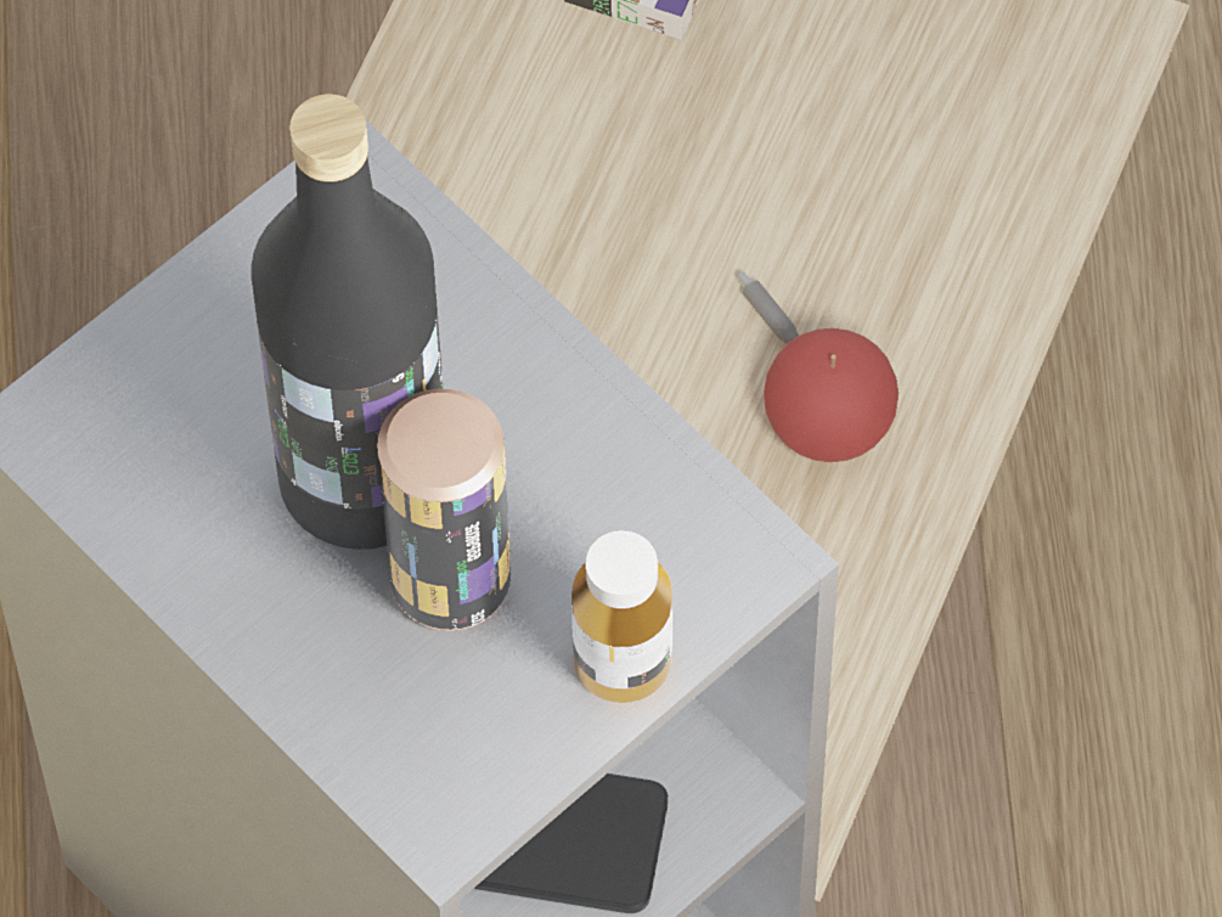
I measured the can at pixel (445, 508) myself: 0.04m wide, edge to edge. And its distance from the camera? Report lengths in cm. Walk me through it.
Physical span = 4.0 cm (from the question)
Opposite edges: (385, 513), (506, 505)
Span in the image = √((506 − 385)² + (513 − 505)²) = 121 px
Focal length ≈ 5470 px
Distance = focal length × physical span / span in the image = 5470 × 4.0 / 121 = 180.8 cm
